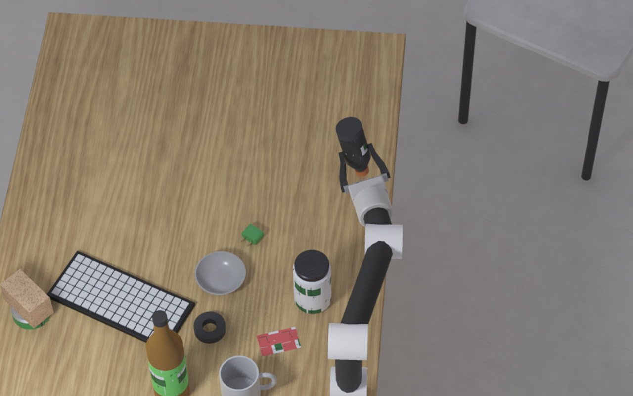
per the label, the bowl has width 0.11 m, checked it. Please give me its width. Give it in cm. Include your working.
Actual size = 11.0 cm (your figure)
There's nothing to calculate: the width is 11.0 cm.
